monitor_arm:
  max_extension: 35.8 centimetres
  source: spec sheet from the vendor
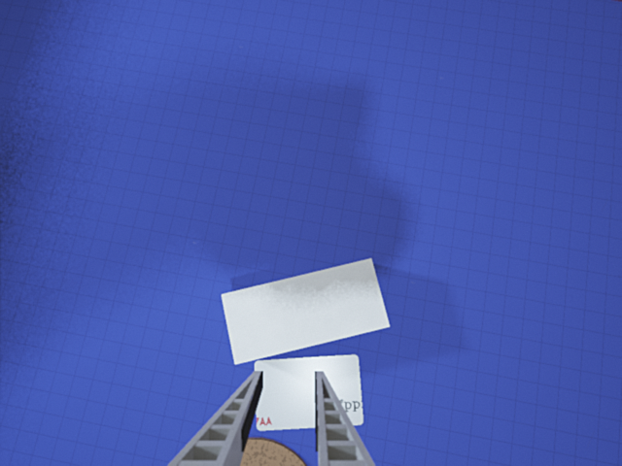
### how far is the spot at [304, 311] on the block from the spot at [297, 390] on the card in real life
7.6 centimetres

